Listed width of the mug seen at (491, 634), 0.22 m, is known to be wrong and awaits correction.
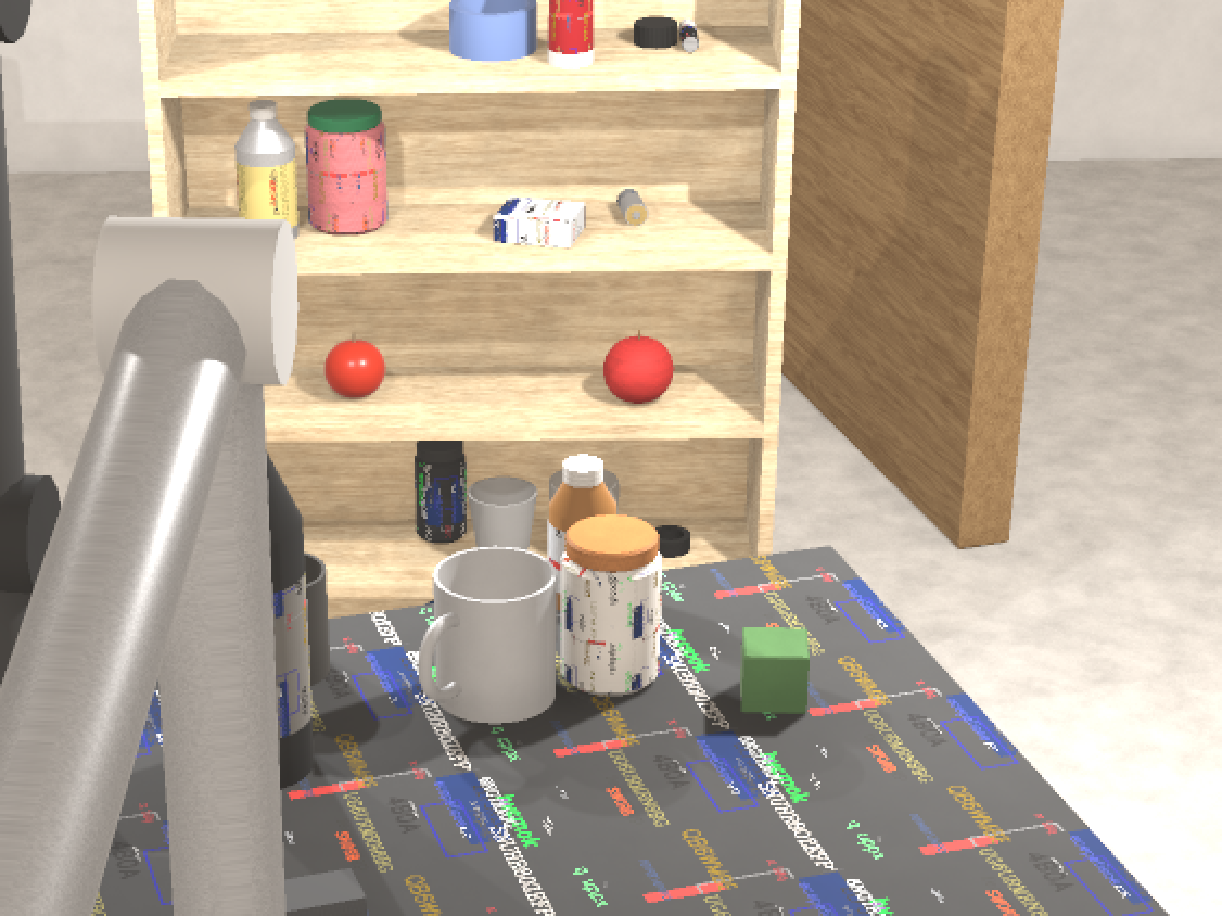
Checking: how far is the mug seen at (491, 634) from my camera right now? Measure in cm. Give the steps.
Real span ≈ 9.4 cm
Edges: (426, 634), (554, 634)
Apparent span = 554 - 426 = 128 px
Focal length ≈ 2730 px
Distance = focal length × real span / apparent span = 2730 × 9.4 / 128 = 200.5 cm
